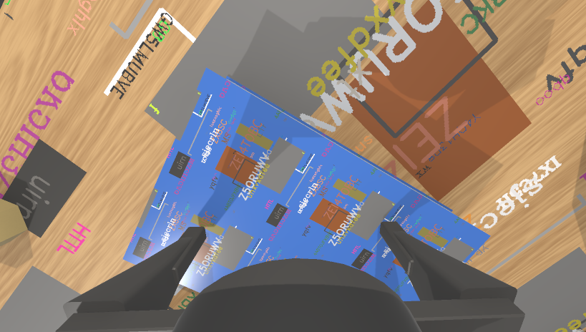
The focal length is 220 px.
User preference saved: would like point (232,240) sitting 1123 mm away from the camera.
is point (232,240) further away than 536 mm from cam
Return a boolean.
False
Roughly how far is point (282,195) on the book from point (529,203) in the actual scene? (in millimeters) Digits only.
173
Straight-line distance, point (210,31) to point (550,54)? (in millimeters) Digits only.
196
